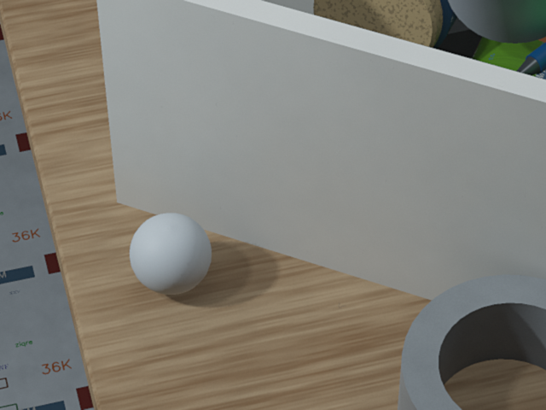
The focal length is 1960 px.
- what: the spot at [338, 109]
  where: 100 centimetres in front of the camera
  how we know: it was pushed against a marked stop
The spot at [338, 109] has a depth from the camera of 100 centimetres.
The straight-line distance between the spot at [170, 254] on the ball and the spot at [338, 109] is 13 centimetres.
